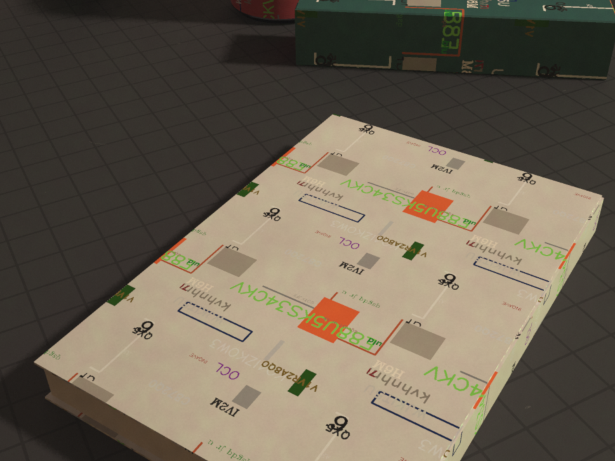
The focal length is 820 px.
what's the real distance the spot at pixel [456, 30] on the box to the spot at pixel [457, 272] I get 8.1 inches.
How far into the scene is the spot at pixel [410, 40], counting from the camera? The spot at pixel [410, 40] sits about 18.8 inches away.
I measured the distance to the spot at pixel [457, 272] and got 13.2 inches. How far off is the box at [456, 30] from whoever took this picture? That's 19.7 inches.
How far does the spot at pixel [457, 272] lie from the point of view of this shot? The answer is 13.2 inches.
